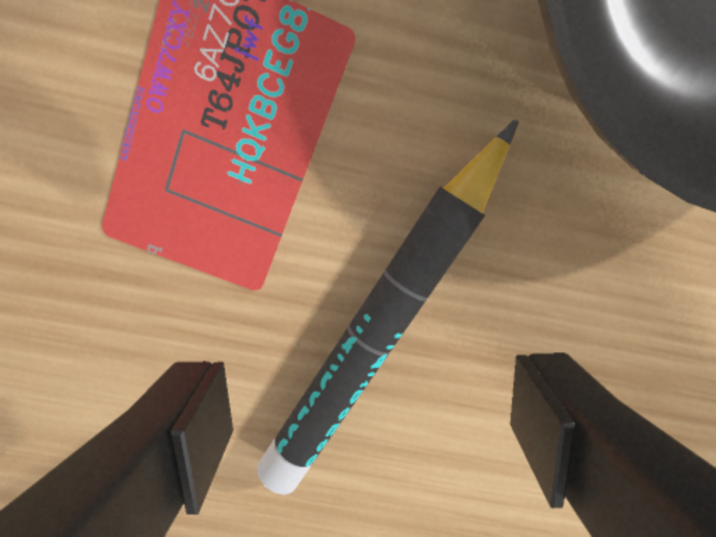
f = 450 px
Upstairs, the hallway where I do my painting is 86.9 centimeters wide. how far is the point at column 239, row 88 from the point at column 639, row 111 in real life 11.4 centimeters
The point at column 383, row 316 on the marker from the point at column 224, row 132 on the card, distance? 7.4 centimeters
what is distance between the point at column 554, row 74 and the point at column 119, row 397 18.1 centimeters
